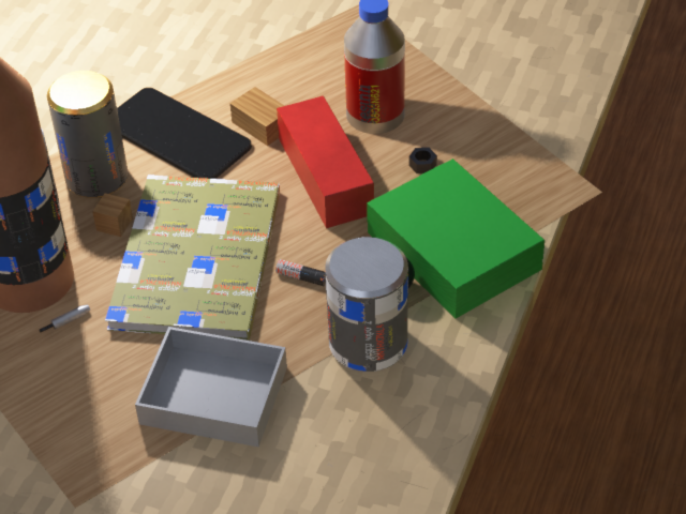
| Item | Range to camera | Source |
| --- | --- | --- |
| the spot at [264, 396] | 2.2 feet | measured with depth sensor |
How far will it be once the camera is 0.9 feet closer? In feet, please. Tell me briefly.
It works out to 1.3 feet.
